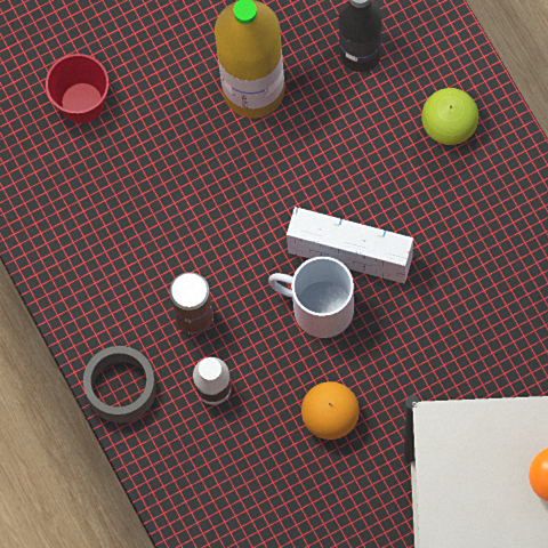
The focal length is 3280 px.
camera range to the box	4.5 meters.
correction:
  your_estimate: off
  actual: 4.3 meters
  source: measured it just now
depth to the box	4.3 meters.
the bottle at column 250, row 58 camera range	4.2 meters.
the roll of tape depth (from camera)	4.3 meters.
